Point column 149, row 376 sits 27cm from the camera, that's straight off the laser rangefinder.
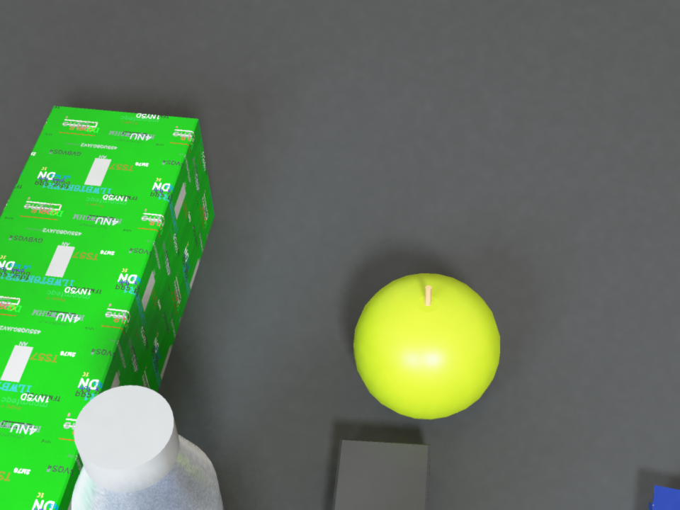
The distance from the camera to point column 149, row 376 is 27cm.
